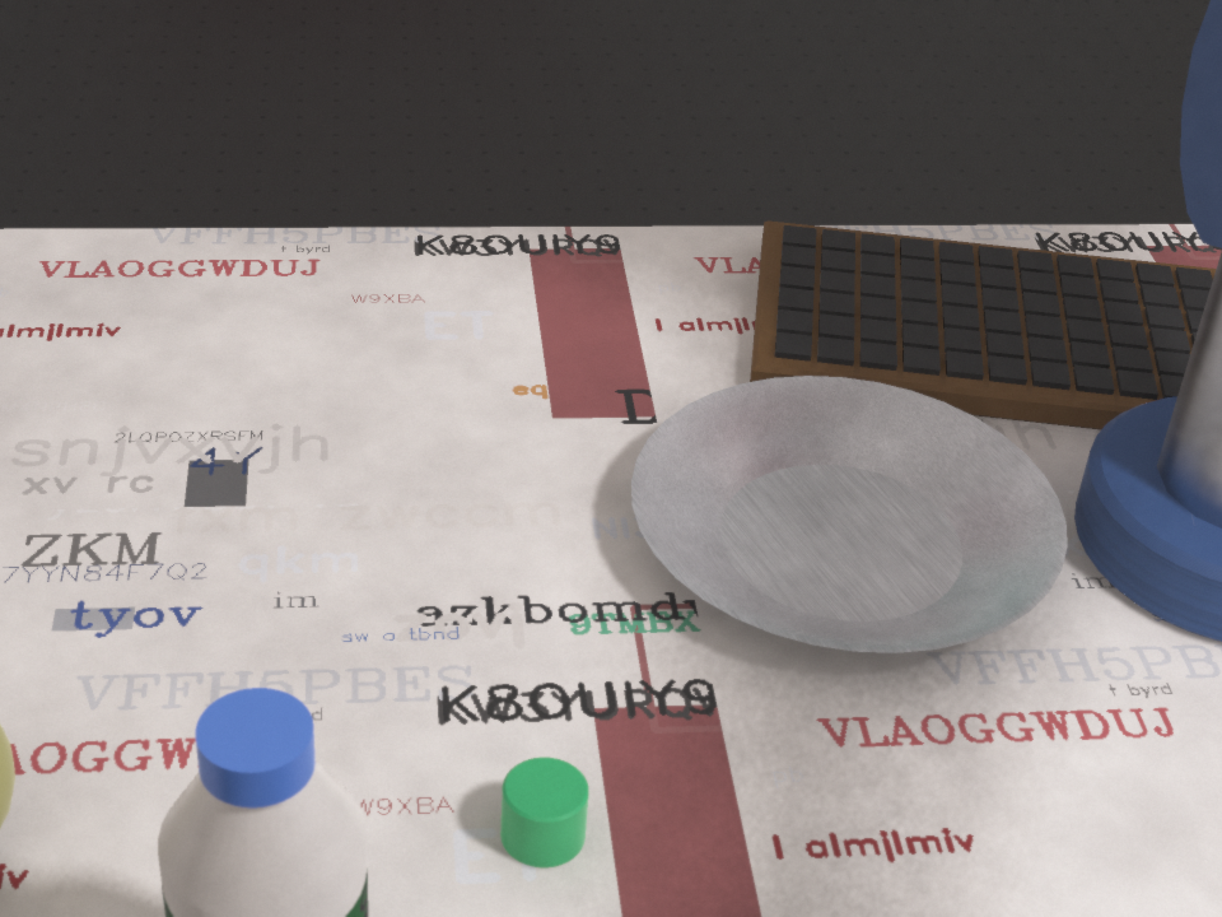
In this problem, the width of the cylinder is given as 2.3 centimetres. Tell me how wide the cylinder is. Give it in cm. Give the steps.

Actual size ≈ 2.3 cm (as stated)
No estimate is needed, so the answer is 2.3 cm.
